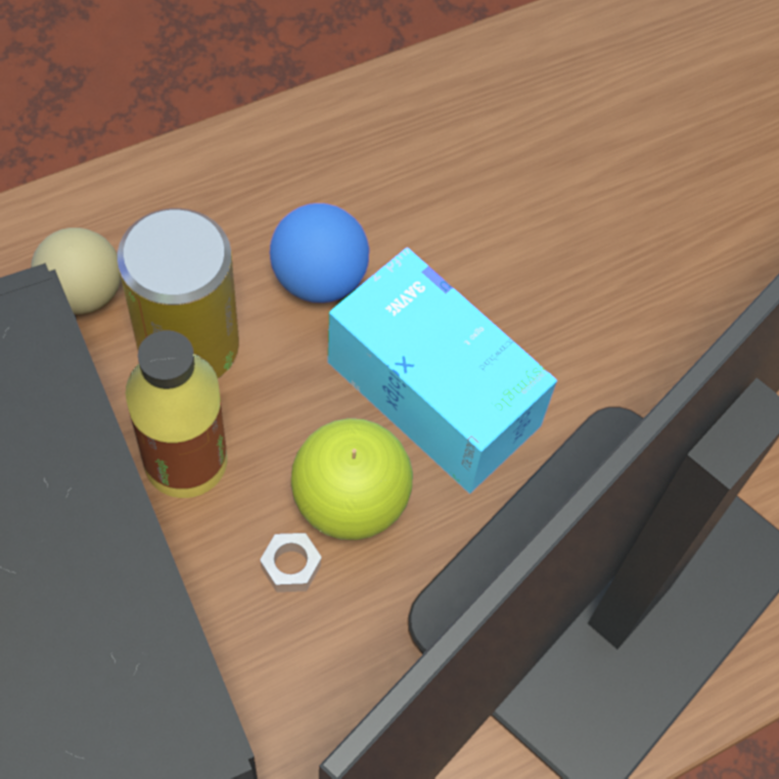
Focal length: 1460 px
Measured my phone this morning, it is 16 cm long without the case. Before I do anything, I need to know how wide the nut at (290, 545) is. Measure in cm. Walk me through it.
Distance ≈ 89.5 cm
Endpoints: (261, 563), (320, 563)
Apparent size = 320 - 261 = 59 px
Actual size = distance · apparent size / focal length = 89.5 · 59 / 1460 = 3.6 cm
